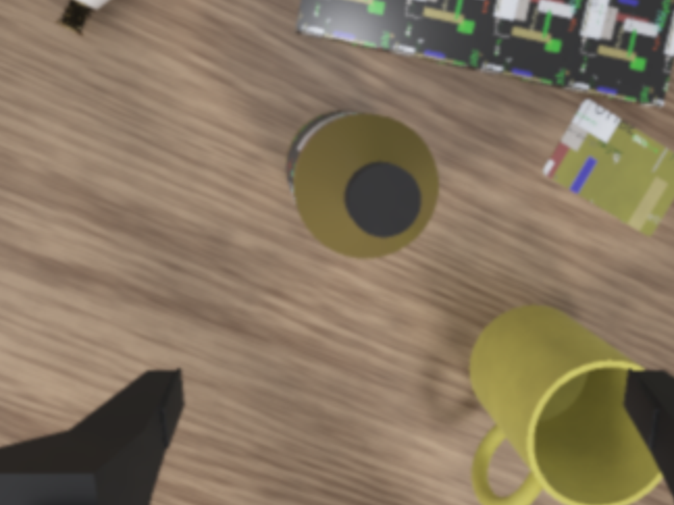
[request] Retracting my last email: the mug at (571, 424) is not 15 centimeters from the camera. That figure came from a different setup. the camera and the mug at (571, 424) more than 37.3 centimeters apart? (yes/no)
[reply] Yes
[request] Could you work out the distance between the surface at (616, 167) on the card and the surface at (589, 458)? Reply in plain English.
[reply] Close to 17.9 centimeters.
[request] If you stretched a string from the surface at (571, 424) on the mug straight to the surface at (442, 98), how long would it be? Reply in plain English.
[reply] About 22.2 centimeters, straight-line.
